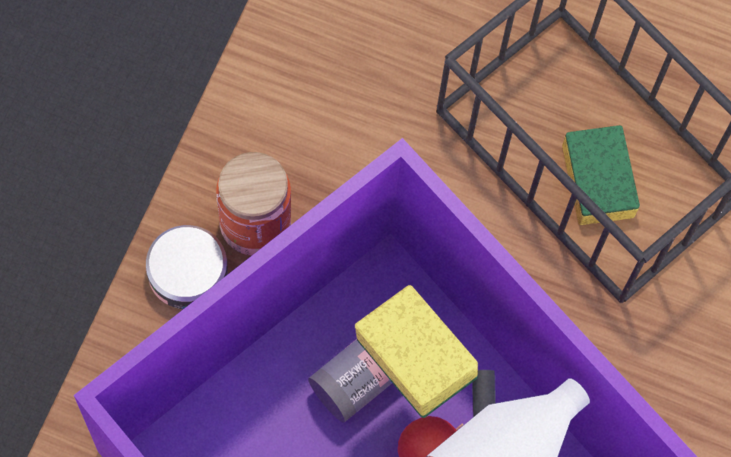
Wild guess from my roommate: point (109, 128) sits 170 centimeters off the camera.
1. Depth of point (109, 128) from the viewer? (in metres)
3.01
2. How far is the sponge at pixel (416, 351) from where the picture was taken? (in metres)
1.76
